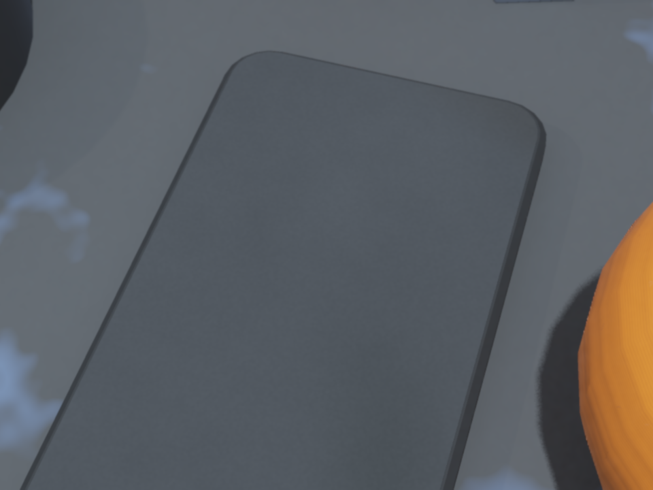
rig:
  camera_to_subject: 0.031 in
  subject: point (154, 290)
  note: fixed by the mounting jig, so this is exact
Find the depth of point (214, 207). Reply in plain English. Its depth is about 9 in.
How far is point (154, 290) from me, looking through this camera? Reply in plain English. That 0.031 in doesn't fit this picture. I'd estimate 8.6 in.
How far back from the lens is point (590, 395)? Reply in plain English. Close to 6.7 in.
